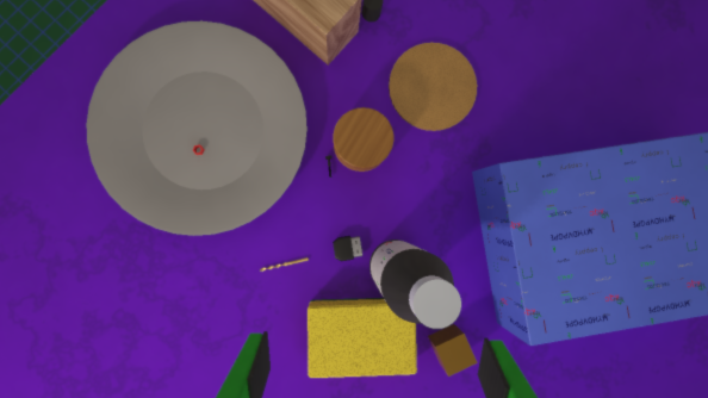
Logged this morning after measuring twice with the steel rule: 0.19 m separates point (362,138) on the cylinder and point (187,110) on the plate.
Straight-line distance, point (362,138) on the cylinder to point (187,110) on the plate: 0.19 m.
